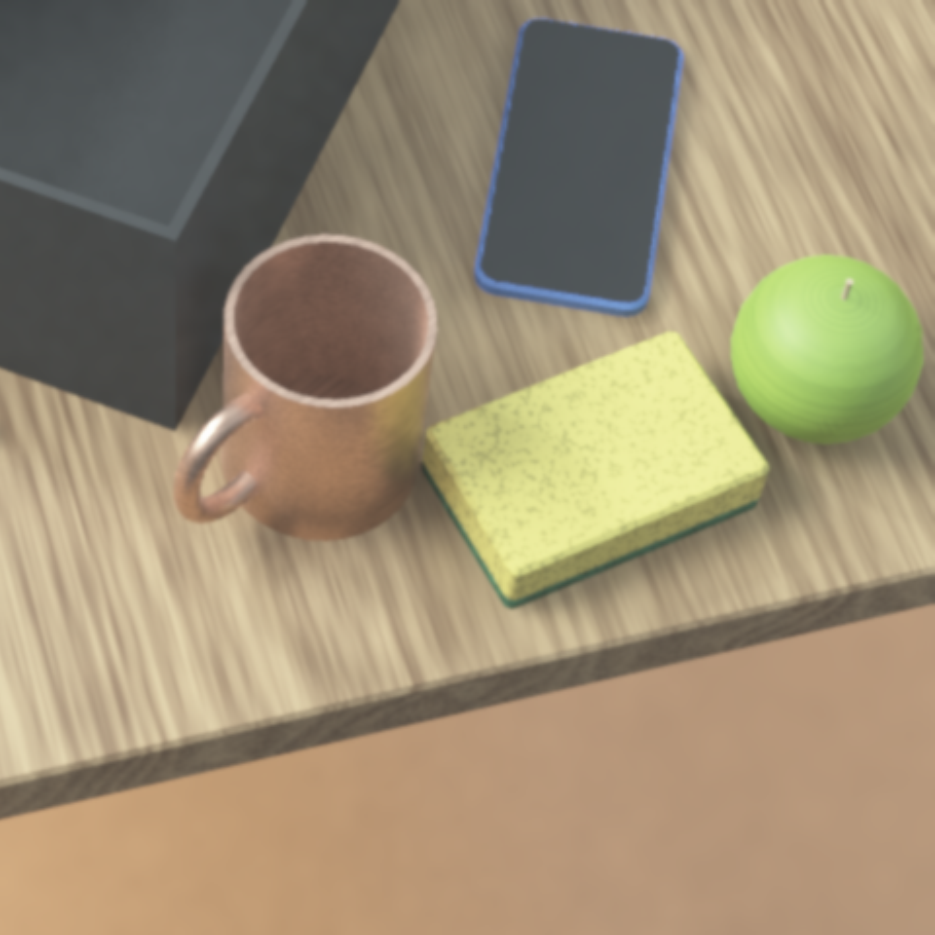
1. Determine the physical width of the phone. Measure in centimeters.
6.9
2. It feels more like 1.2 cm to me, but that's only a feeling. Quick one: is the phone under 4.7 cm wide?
no
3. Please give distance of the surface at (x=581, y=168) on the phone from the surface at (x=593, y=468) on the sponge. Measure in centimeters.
16
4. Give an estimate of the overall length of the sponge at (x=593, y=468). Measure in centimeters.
11.3
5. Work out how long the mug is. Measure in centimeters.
11.4
